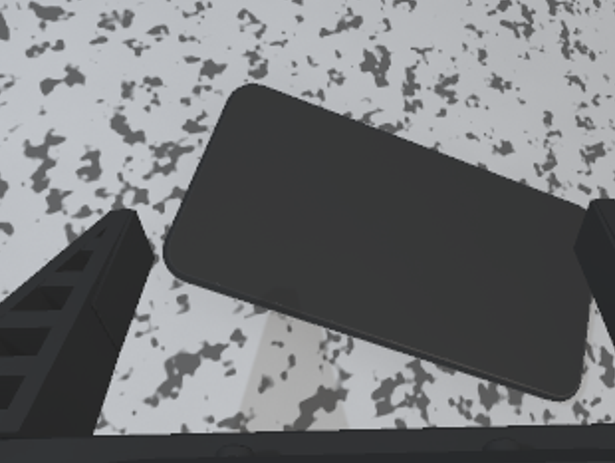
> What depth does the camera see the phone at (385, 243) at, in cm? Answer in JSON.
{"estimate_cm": 17.4}
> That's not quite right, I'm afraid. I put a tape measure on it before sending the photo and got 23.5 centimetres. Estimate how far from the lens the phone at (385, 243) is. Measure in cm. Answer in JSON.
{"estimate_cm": 23.5}
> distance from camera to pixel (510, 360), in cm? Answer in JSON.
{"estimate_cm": 23.4}
